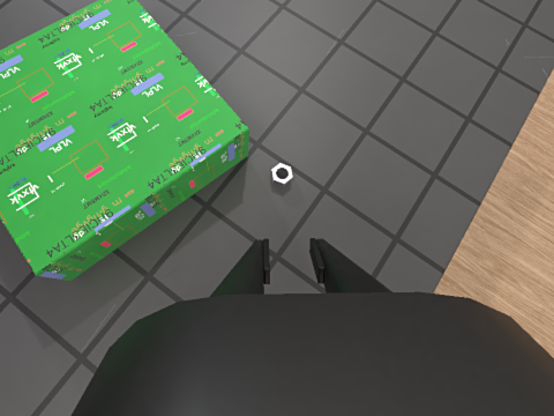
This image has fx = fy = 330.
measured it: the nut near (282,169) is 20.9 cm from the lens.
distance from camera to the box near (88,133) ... 16.9 cm
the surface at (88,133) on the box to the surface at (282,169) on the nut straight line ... 11.2 cm
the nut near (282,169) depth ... 20.9 cm
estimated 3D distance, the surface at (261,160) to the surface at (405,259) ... 10.8 cm
